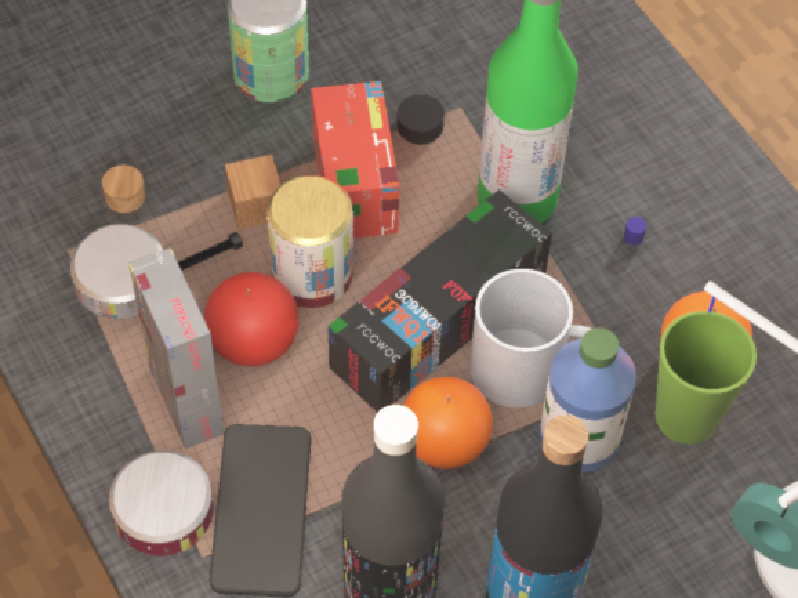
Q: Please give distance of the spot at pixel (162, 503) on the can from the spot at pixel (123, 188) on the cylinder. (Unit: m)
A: about 0.34 m
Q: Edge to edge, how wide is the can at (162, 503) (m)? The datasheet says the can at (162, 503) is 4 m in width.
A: Roughly 0.08 m. The 4 m figure must have the wrong number or unit.
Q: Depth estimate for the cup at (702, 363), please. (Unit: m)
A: about 1.41 m
